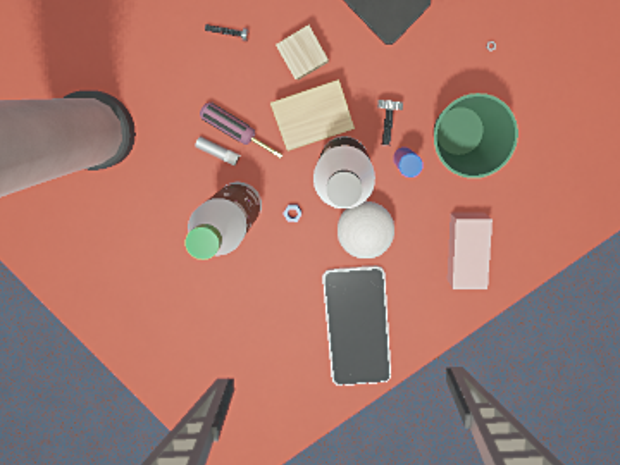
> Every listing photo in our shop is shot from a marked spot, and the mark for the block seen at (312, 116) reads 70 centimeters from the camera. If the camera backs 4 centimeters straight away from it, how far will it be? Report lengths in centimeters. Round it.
74 centimeters
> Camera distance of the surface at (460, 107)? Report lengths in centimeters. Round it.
About 73 centimeters
